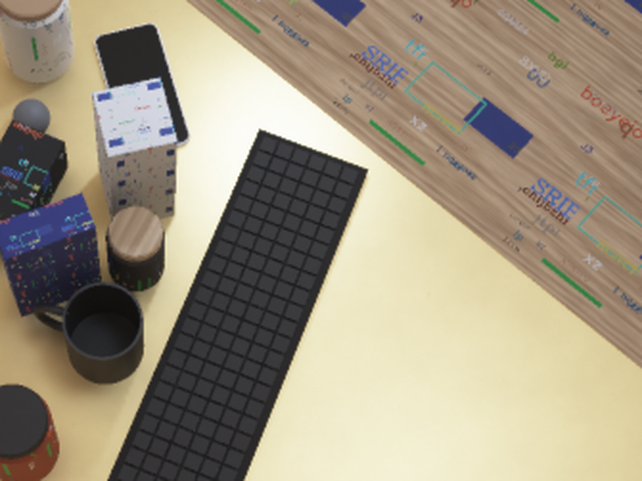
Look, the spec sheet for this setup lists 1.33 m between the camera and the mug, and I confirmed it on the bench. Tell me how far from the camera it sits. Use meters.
1.33 m.
